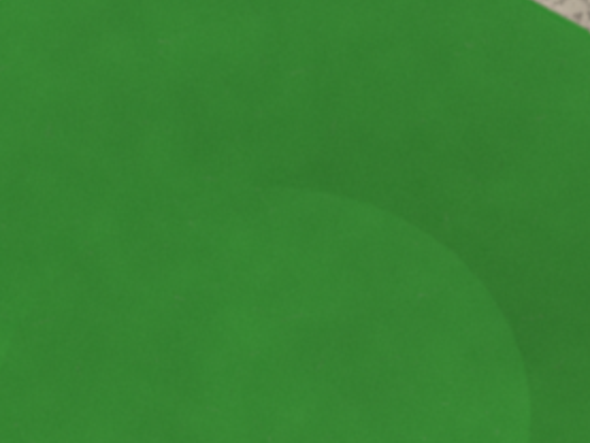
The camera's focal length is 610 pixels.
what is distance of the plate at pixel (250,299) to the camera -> I'd say 0.132 m.
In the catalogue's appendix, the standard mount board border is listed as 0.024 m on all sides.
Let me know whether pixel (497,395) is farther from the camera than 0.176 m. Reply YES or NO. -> NO
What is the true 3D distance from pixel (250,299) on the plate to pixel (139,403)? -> My estimate is 0.034 m.
